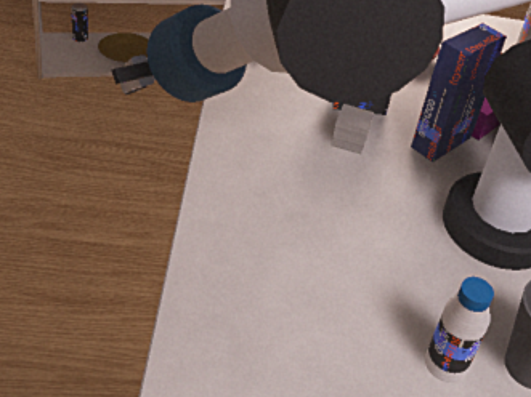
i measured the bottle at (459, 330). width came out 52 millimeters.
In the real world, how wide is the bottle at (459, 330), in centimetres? 5.2
